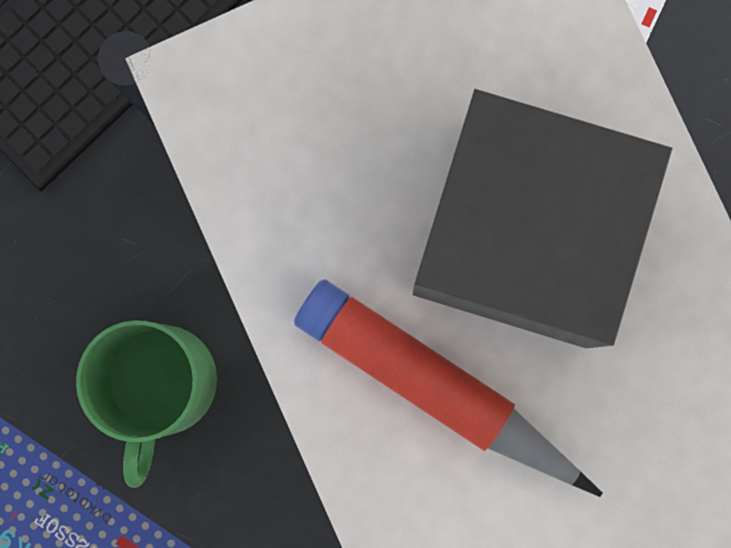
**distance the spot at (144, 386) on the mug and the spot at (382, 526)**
About 64.2 centimetres

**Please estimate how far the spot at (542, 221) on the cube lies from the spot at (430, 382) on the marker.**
About 6.9 centimetres

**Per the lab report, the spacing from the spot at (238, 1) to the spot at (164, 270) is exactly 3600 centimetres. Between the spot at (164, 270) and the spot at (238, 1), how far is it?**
It looks closer to 22.3 centimetres, so I'd double-check that 3600 centimetres.

